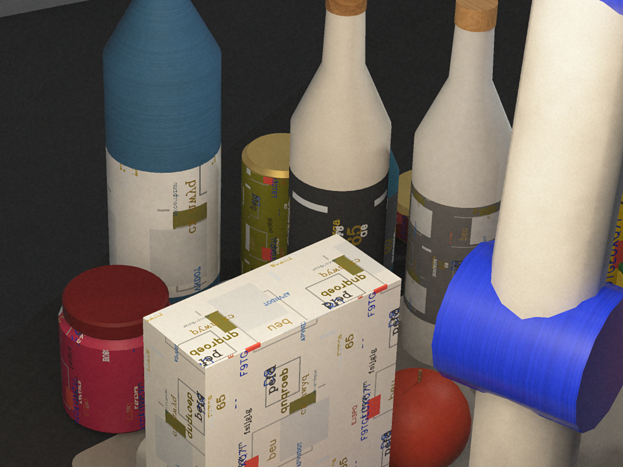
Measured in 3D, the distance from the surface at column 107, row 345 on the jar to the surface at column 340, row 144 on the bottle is 22.5 centimeters.
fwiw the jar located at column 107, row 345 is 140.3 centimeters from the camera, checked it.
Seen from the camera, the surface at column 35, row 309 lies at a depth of 308.8 centimeters.
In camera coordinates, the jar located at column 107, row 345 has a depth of 140.3 centimeters.
